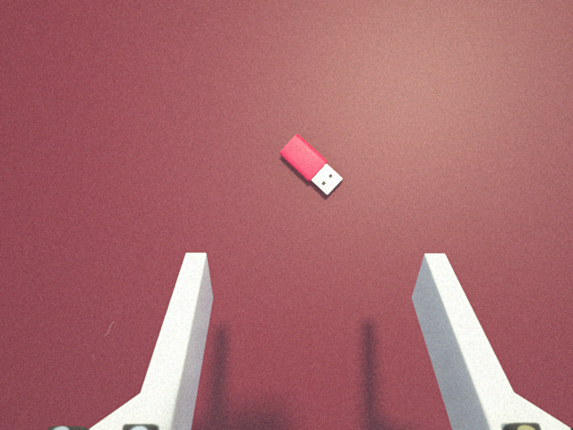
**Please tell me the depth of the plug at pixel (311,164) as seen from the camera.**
The plug at pixel (311,164) sits about 0.218 m away.

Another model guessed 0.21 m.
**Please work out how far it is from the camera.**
I'd say 0.218 m.

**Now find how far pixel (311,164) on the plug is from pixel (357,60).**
Estimated: 0.062 m.

